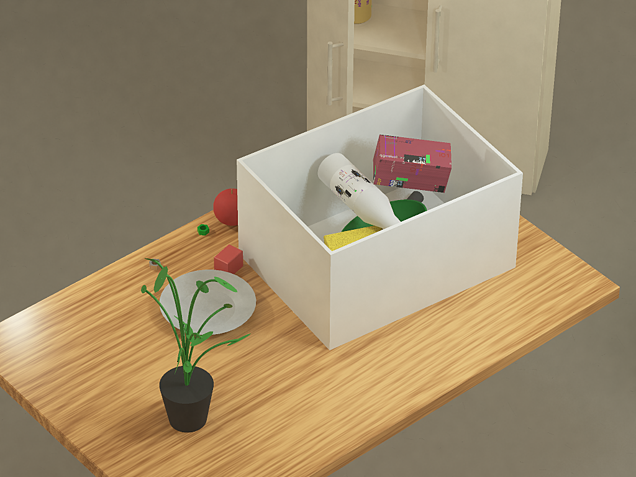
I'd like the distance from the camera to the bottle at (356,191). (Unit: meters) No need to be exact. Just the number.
4.3
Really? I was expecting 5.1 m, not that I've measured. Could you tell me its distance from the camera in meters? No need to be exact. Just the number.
4.3
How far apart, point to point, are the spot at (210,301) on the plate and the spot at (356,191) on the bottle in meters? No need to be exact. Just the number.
0.3
